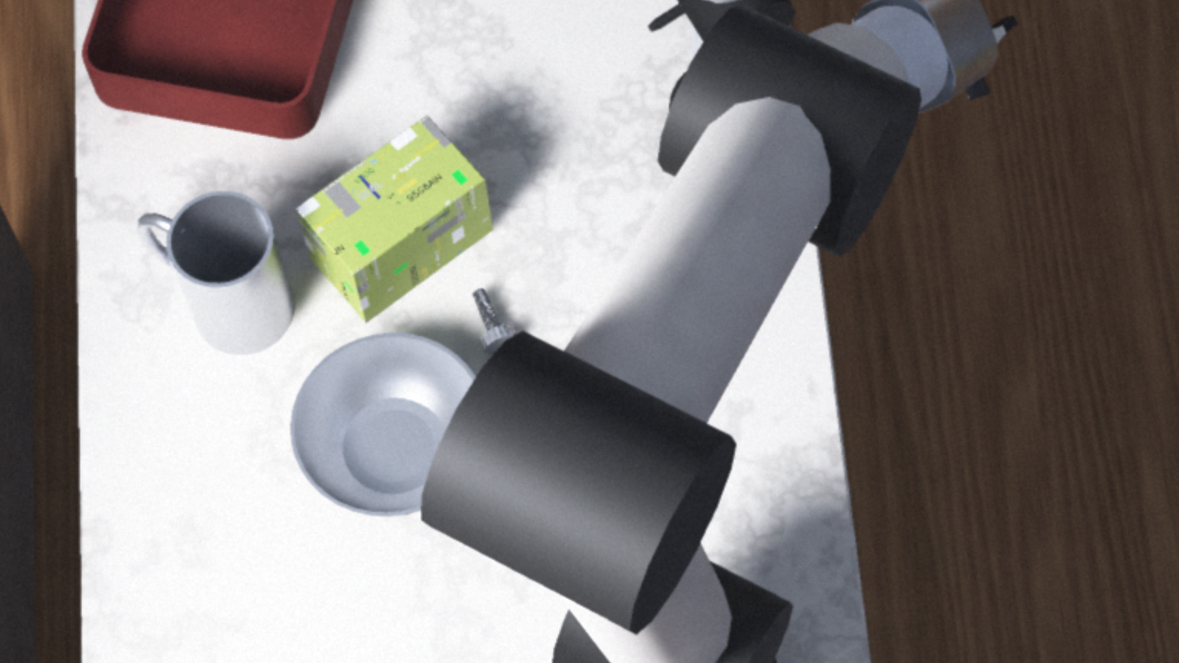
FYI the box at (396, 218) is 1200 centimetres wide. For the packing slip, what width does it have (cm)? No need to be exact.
That 1200 centimetres doesn't fit this picture. I'd estimate 12 centimetres.
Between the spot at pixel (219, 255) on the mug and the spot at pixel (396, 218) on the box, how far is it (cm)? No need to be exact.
14 centimetres
